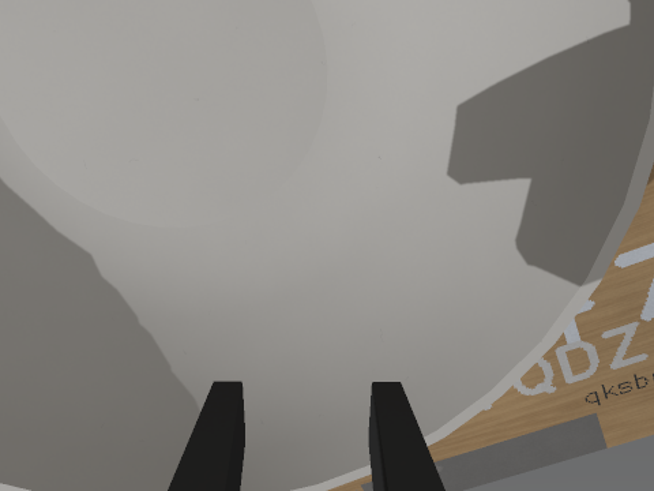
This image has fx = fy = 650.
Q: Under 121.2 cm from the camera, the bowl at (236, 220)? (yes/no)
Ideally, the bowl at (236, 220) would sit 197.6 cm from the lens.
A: yes
